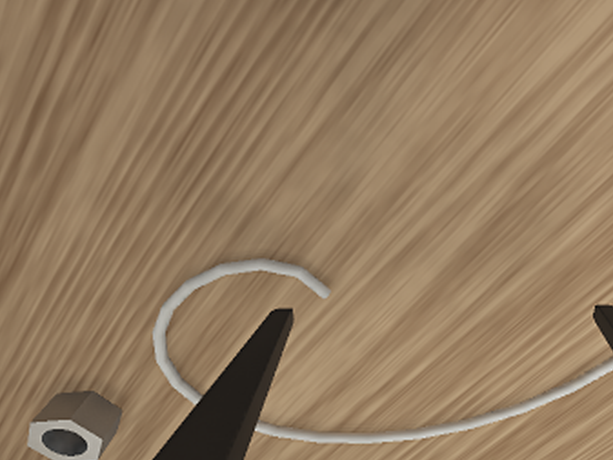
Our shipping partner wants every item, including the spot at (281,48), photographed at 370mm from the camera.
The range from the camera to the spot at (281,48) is 116mm.
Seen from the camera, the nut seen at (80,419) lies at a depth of 189mm.
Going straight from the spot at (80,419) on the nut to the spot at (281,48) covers 162mm.
